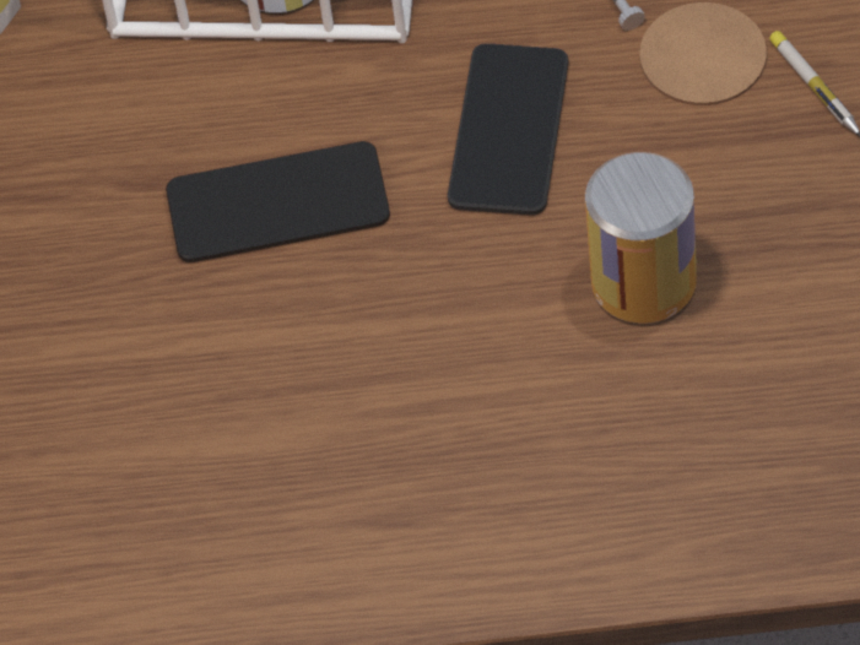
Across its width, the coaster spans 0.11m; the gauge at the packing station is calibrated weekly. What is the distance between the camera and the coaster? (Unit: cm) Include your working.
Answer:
True span ≈ 11.0 cm (given)
Endpoints: (641, 53), (766, 53)
Span in pixels = 766 − 641 = 125 px
Focal length ≈ 3870 px
Depth = focal length × true span / span in pixels = 3870 × 11.0 / 125 = 340.6 cm
